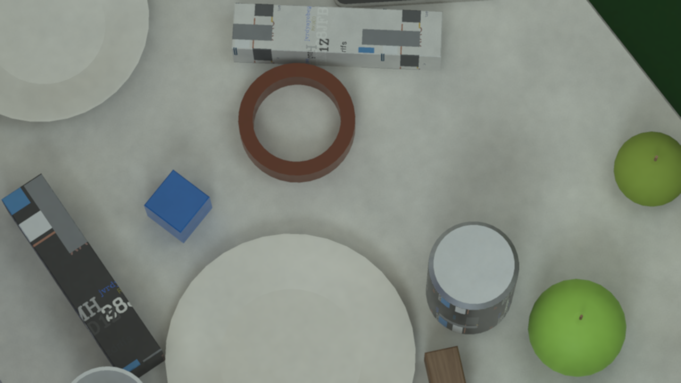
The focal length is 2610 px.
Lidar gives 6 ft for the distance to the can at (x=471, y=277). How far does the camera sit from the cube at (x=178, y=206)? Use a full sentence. Seen from the camera, the cube at (x=178, y=206) lies at a depth of 6 ft.
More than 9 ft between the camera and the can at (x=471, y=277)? No
